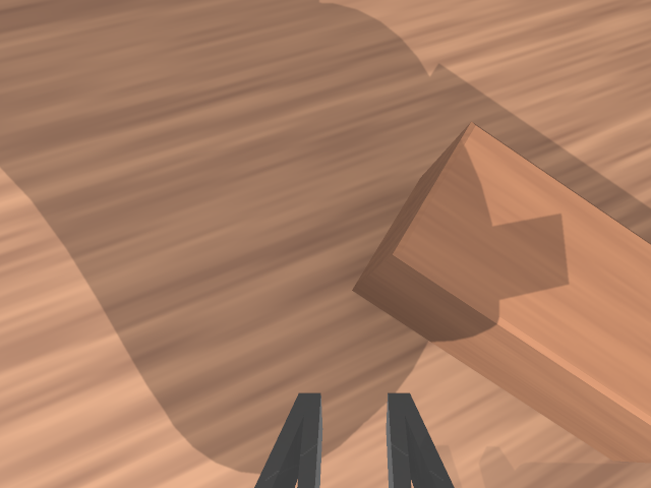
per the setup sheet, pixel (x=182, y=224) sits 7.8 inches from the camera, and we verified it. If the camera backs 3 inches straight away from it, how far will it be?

10.8 inches

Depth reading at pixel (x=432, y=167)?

7.9 inches

